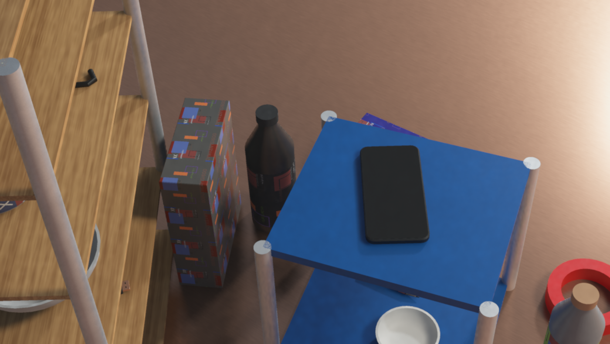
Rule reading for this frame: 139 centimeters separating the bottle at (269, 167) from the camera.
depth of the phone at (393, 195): 119.2 centimeters.
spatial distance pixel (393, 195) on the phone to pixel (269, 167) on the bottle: 25.6 centimeters.
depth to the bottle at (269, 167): 139 centimeters.
